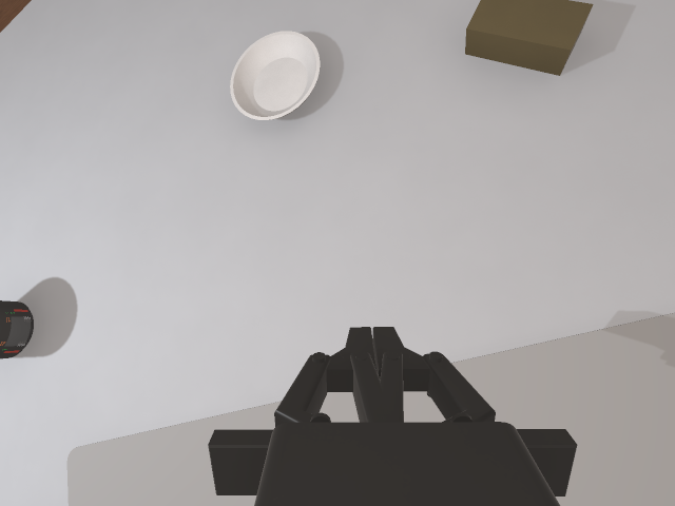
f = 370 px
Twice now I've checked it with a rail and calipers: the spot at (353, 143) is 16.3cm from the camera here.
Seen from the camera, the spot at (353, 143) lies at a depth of 16.3cm.
